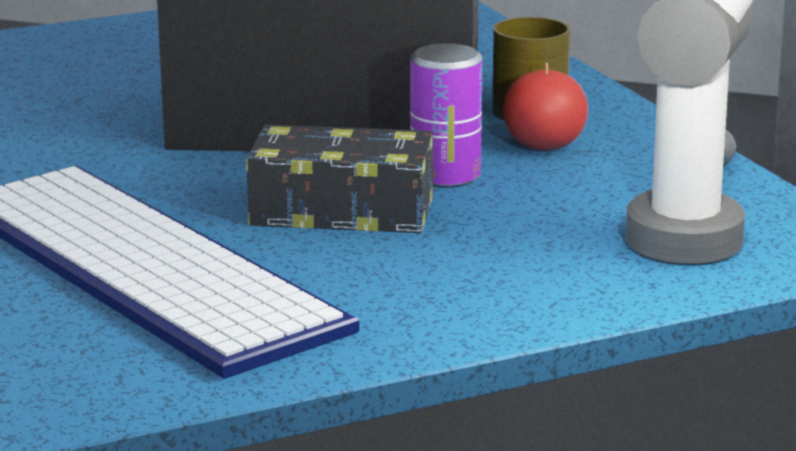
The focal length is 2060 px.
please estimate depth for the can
roughly 1.89 meters
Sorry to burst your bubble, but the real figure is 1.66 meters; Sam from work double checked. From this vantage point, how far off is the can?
1.66 meters
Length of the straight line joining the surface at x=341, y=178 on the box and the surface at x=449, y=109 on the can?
roughly 0.12 meters
